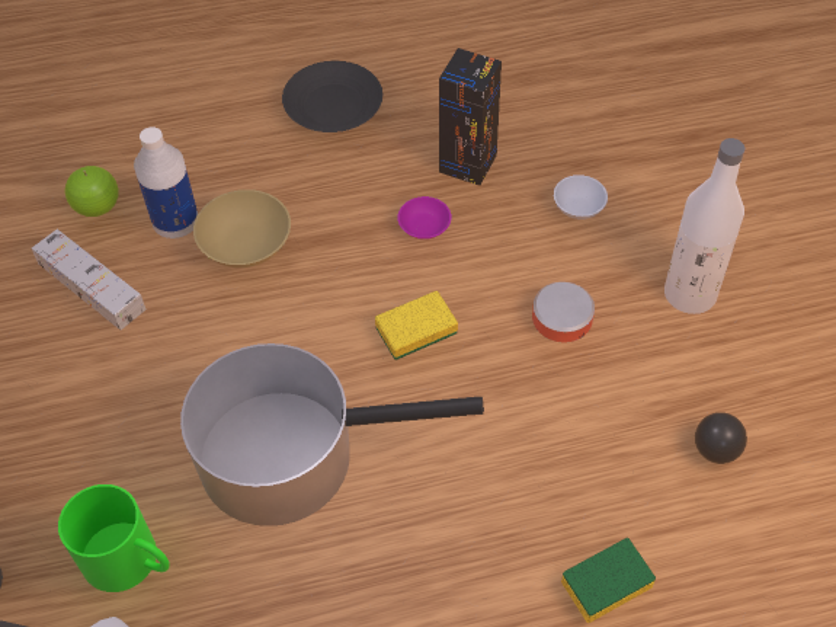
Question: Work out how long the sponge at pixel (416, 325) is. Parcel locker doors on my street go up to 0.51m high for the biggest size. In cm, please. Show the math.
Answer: Depth ≈ 162.5 cm
Endpoints: (382, 339), (450, 310)
Size in pixels = √((450 - 382)² + (339 - 310)²) = 74 px
Focal length ≈ 1190 px
Physical size = depth × size in pixels / focal length = 162.5 × 74 / 1190 = 10.1 cm
